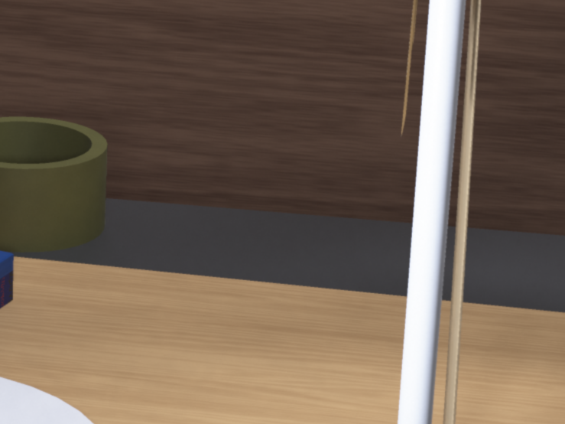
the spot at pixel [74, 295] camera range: 1.31 m.
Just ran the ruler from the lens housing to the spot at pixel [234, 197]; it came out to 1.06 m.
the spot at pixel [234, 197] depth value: 1.06 m.
